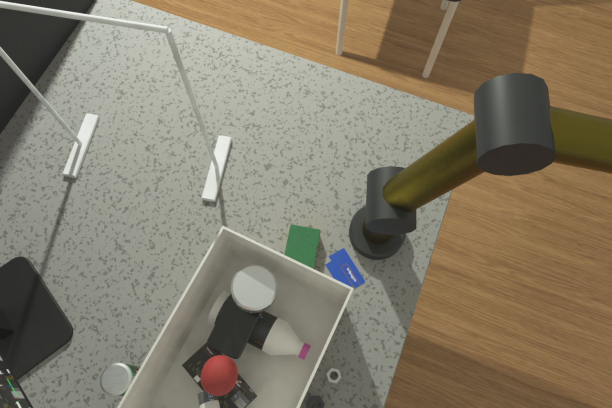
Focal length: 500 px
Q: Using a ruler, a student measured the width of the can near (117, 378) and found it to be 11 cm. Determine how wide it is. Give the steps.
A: Real span = 11.0 cm (as stated)
Answer: 11.0 cm
